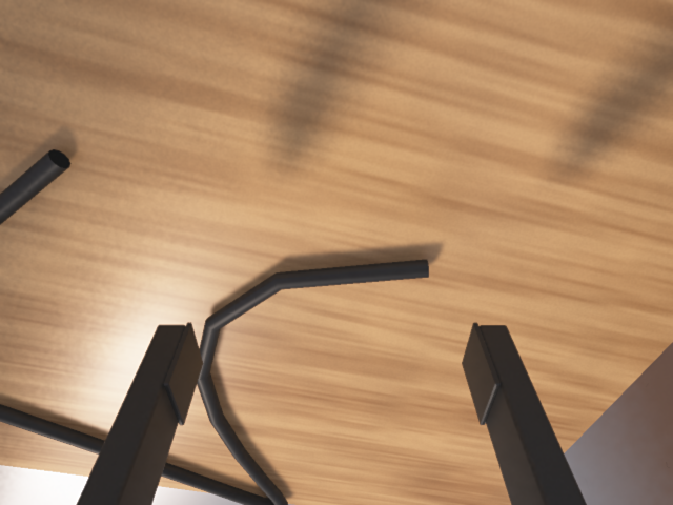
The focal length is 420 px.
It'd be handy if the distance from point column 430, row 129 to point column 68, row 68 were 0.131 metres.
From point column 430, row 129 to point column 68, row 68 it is 0.105 metres.
